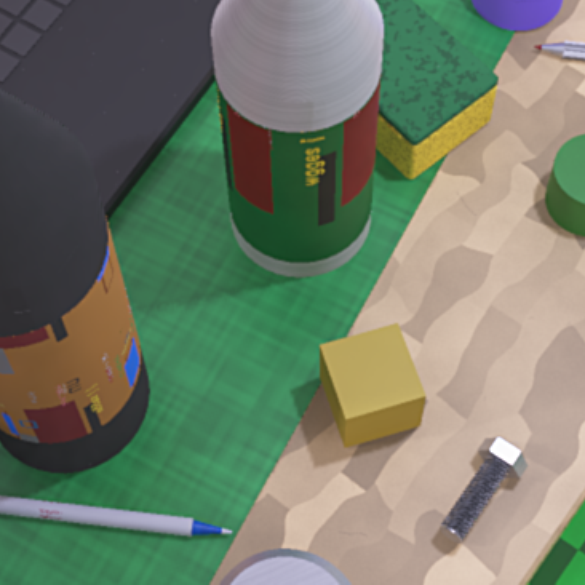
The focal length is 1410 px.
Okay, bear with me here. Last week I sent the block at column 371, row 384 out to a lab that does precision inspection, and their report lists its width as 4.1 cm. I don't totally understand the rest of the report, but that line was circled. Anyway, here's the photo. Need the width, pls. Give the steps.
Actual span ≈ 4.1 cm (given)
Answer: 4.1 cm
